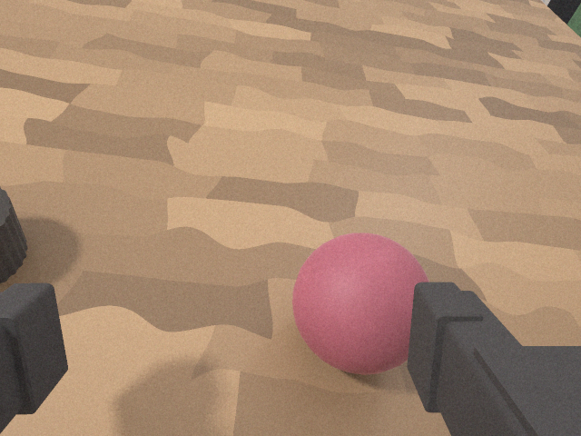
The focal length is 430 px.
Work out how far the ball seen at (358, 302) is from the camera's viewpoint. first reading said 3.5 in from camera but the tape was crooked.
4.5 in
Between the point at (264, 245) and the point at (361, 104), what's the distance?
5.1 in
